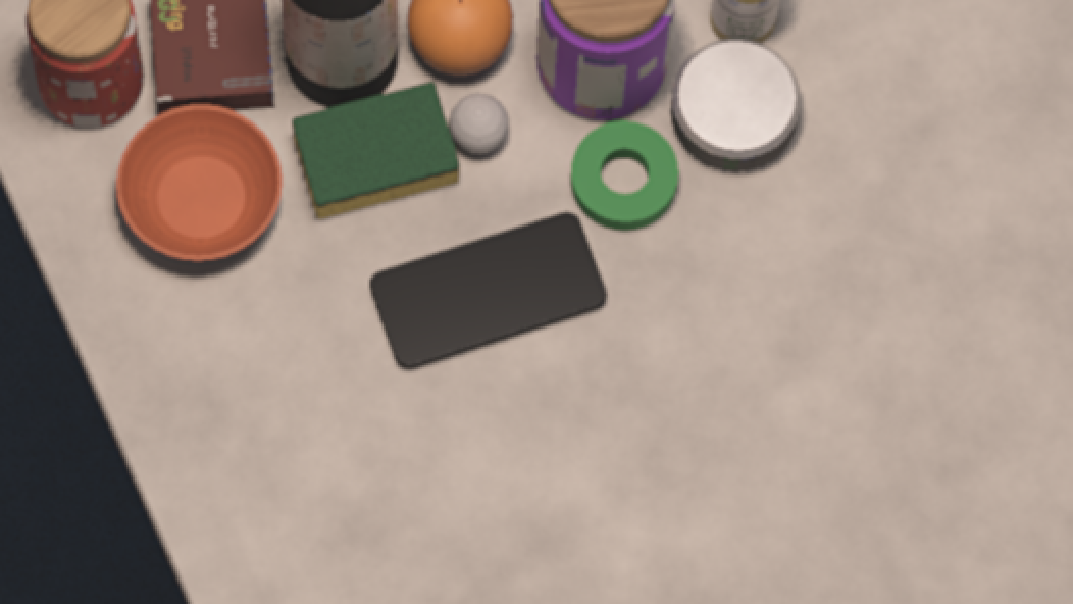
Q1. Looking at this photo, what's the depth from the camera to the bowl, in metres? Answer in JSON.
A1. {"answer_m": 3.08}

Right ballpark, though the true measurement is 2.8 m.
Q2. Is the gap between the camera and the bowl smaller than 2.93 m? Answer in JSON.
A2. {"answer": true}

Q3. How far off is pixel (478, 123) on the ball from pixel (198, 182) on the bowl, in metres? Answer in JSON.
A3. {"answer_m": 0.17}

